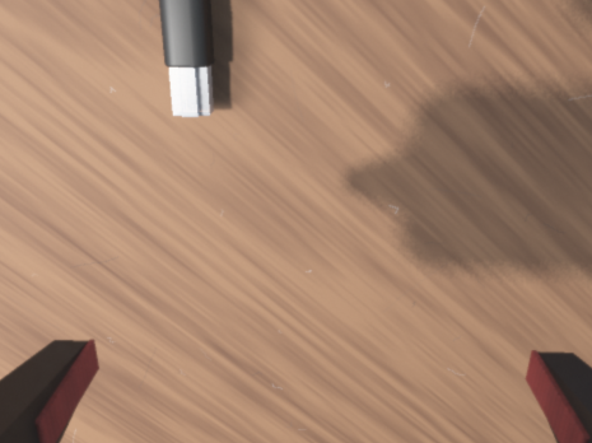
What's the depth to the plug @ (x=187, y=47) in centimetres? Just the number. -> 15.9
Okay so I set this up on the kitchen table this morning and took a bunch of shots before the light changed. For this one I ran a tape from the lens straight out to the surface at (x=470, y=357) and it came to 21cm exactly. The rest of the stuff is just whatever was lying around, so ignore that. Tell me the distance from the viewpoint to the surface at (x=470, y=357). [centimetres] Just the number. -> 21
